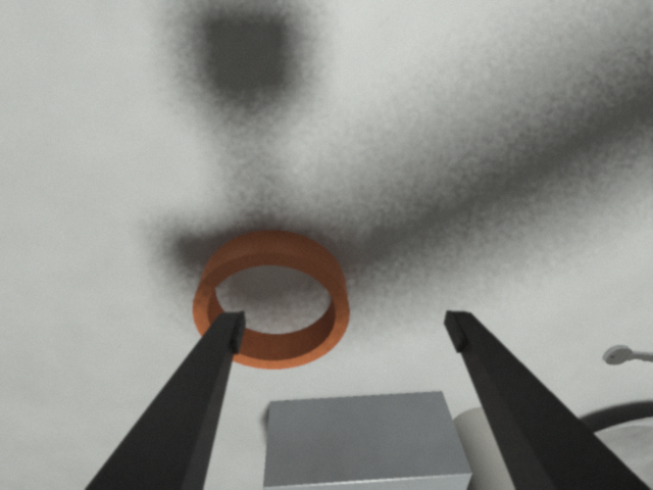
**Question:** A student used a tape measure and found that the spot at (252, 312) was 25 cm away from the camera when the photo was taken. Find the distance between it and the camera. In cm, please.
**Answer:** 25 cm

